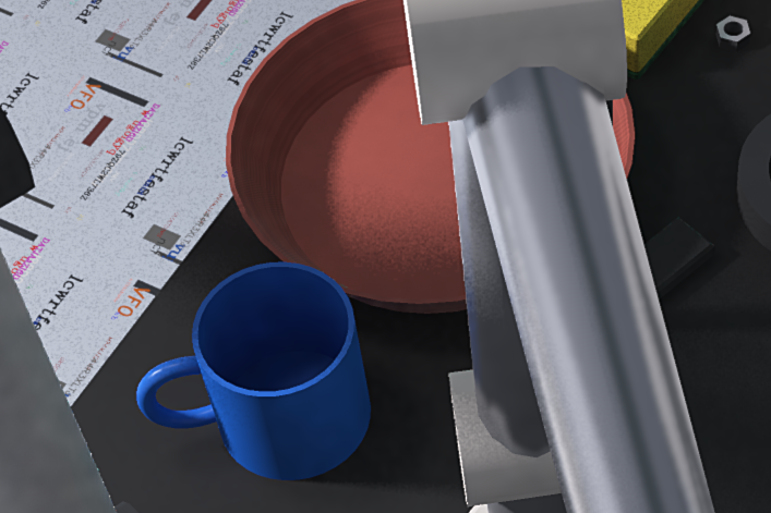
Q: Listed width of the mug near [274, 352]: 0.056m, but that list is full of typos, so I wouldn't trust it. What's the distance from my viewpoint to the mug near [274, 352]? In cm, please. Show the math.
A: Real span ≈ 10.8 cm
Endpoints: (193, 325), (369, 413)
Span in the image = √((369 − 193)² + (413 − 325)²) = 197 px
Focal length ≈ 1980 px
Distance from the camera = focal length × real span / span in the image = 1980 × 10.8 / 197 = 108.5 cm
